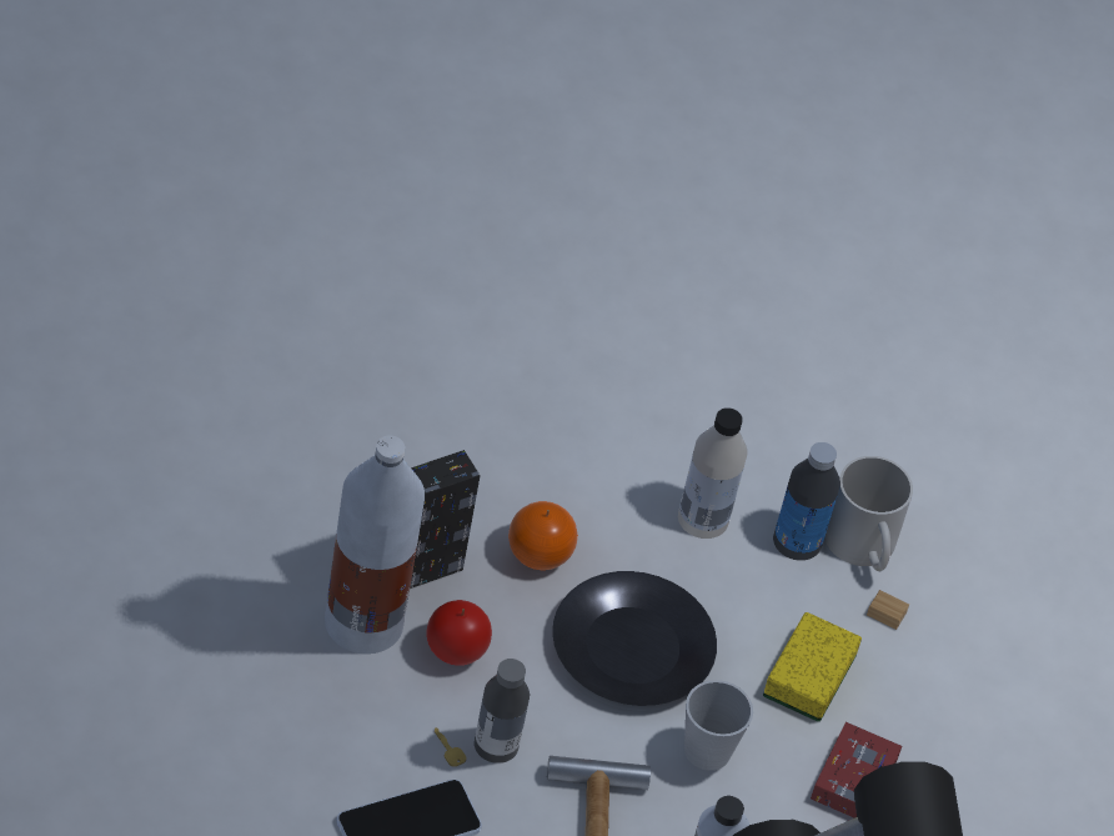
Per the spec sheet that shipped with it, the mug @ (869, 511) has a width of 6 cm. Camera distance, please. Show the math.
Actual size = 6.0 cm (from the question)
Edges: (836, 502), (903, 520)
Size in pixels = sqrt((903 - 836)^2 + (520 - 502)^2) = 69 px
Focal length ≈ 3860 px
Depth = focal length * actual size / size in pixels = 3860 * 6.0 / 69 = 335.7 cm
